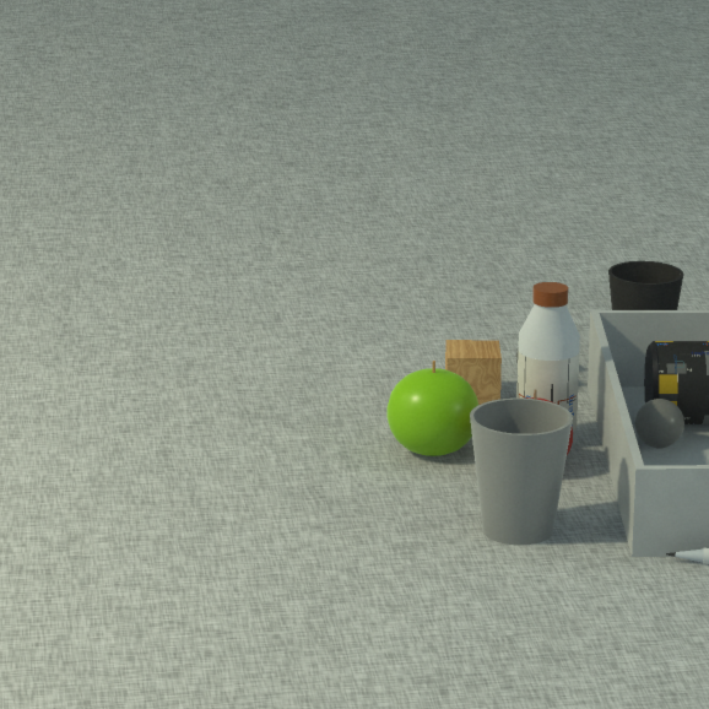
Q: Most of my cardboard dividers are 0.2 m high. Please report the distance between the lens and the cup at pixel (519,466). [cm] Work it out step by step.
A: Physical size ≈ 11.9 cm
Edge pixels: (521, 399), (521, 544)
Size in pixels = 544 − 399 = 145 px
Focal length ≈ 2620 px
Depth = focal length × physical size ÷ size in pixels = 2620 × 11.9 ÷ 145 = 215.0 cm
